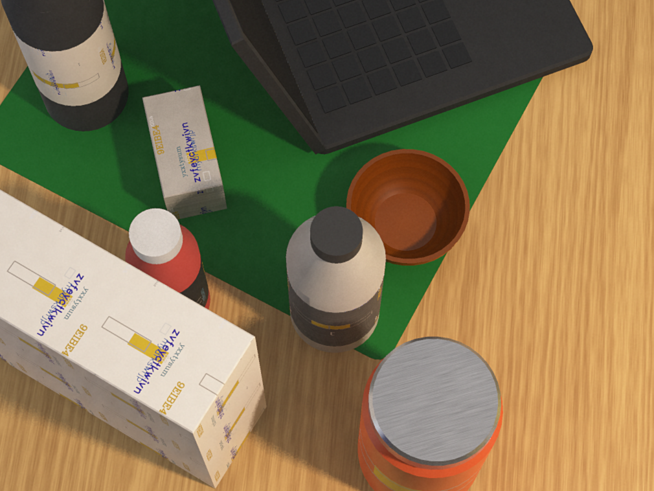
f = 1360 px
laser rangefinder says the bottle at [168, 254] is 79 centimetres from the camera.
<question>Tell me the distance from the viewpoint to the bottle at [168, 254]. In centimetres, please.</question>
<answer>79cm.</answer>
